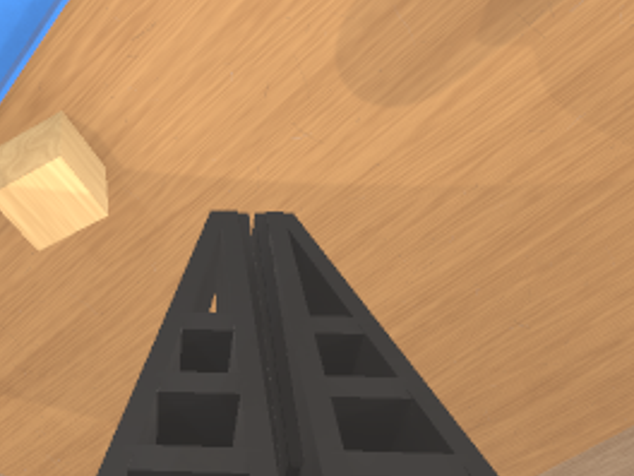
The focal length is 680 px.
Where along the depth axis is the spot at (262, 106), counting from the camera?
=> About 0.399 meters
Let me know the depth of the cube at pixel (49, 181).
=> About 0.335 meters
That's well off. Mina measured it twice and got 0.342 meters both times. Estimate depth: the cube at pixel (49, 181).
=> 0.342 meters
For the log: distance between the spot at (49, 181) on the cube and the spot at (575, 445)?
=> About 0.618 meters
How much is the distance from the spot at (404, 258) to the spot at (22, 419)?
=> About 0.331 meters
